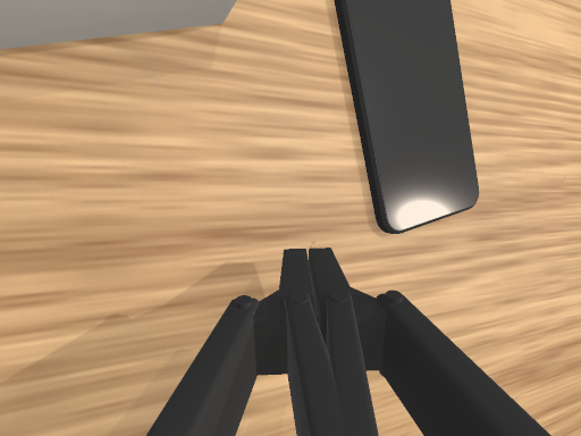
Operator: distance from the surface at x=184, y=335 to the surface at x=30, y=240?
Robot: ~6.5 cm
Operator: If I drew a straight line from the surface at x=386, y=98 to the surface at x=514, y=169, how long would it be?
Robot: ~11.2 cm
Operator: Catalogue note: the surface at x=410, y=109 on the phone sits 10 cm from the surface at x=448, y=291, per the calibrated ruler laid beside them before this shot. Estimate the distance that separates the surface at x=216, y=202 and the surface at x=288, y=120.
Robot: ~4.8 cm
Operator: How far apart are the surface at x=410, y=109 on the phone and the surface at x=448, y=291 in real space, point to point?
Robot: 10 cm
